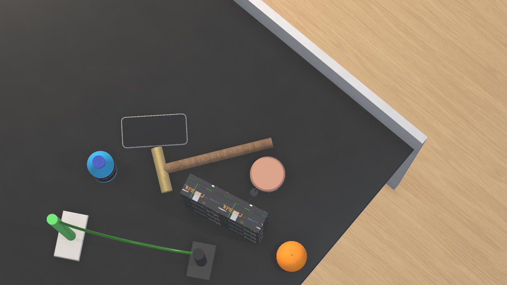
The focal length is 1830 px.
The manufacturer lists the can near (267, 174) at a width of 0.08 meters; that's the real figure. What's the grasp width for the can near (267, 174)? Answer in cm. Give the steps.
Actual span ≈ 8.0 cm (from the question)
Answer: 8.0 cm
